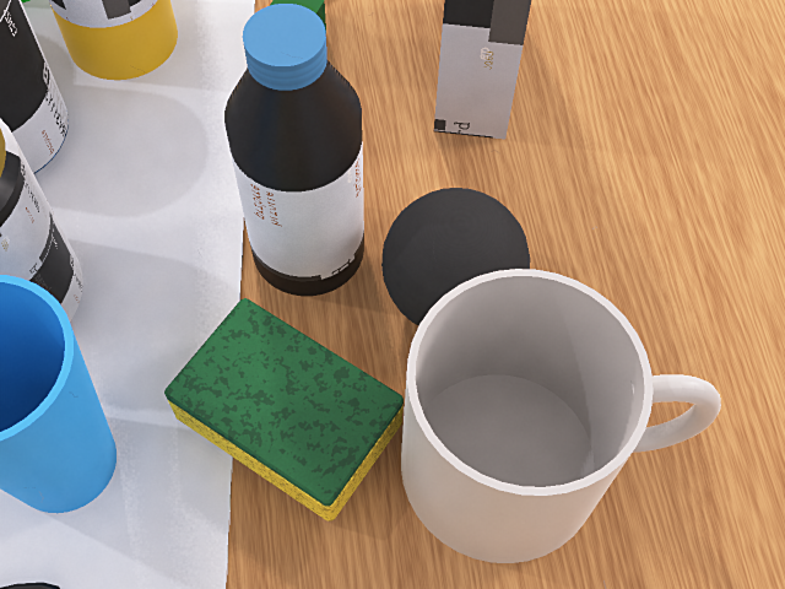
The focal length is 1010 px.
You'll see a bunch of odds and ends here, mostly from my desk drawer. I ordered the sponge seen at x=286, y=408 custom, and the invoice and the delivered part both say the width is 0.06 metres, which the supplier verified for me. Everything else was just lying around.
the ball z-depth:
0.423 metres.
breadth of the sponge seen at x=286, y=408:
0.06 metres.
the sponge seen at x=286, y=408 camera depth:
0.423 metres.
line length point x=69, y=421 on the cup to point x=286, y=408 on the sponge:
0.095 metres.
